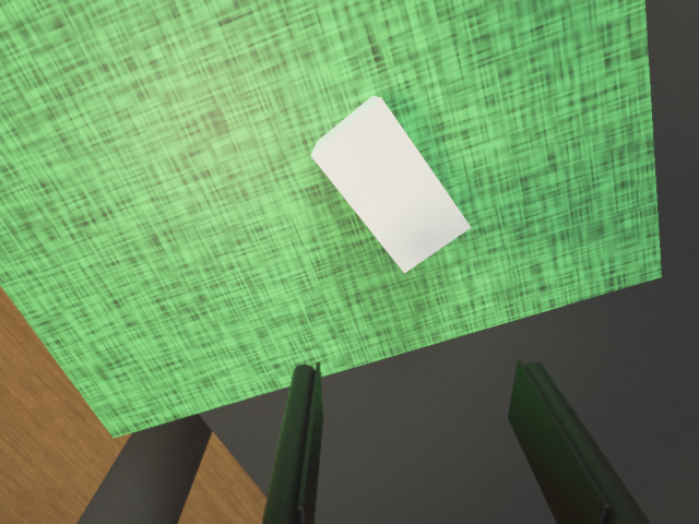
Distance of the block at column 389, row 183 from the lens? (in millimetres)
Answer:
158 mm.
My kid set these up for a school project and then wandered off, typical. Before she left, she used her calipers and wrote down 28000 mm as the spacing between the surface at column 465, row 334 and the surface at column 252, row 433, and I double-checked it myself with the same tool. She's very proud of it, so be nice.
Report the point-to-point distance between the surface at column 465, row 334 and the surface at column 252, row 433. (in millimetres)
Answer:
About 145 mm, going by the photo. Is 28000 mm a typo?
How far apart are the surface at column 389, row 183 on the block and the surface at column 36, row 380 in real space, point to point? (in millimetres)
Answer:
1396 mm.
